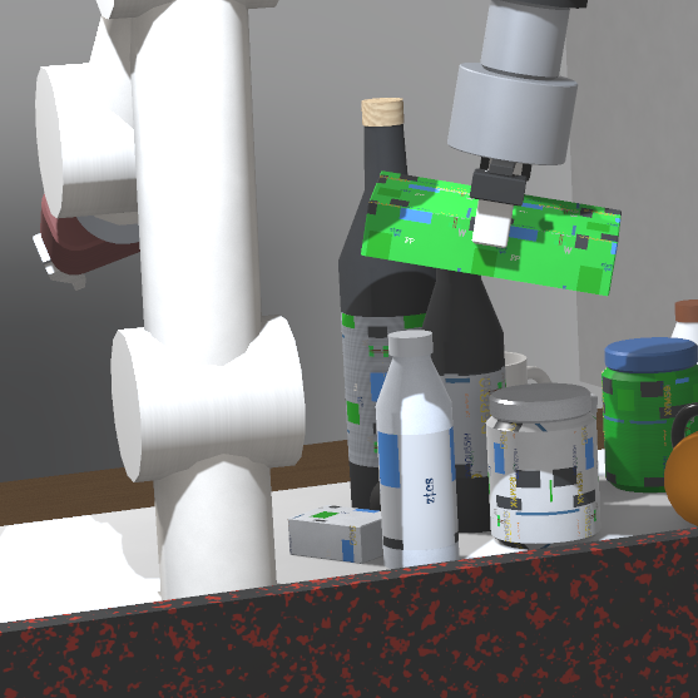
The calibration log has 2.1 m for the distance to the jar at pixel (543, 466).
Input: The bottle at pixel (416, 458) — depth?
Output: 2.07 m
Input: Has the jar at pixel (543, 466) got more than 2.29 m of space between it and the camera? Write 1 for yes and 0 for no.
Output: 0
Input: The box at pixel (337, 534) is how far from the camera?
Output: 2.11 m
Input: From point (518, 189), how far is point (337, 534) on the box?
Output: 0.29 m
